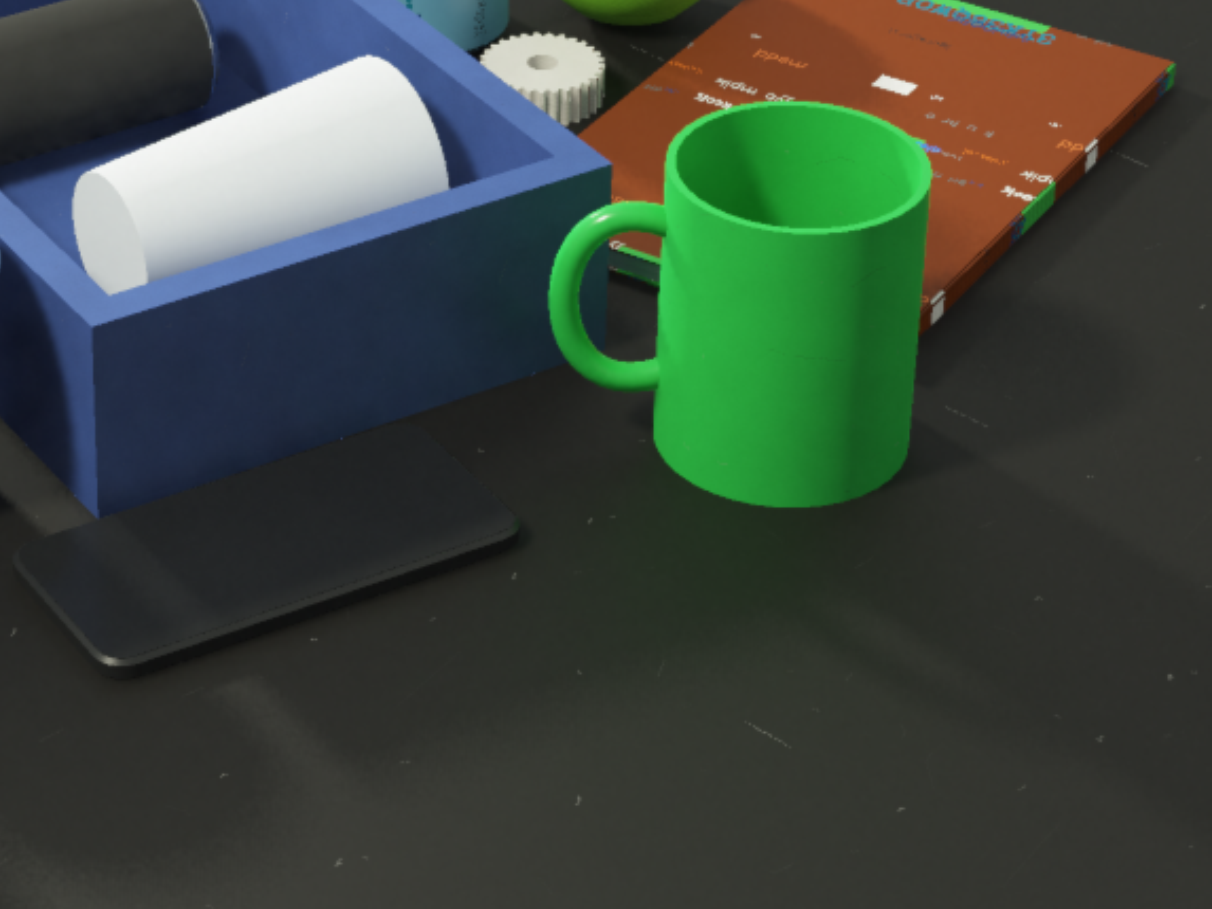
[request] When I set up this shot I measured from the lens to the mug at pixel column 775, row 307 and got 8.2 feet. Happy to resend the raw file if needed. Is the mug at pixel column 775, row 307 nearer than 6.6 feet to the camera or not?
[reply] No.
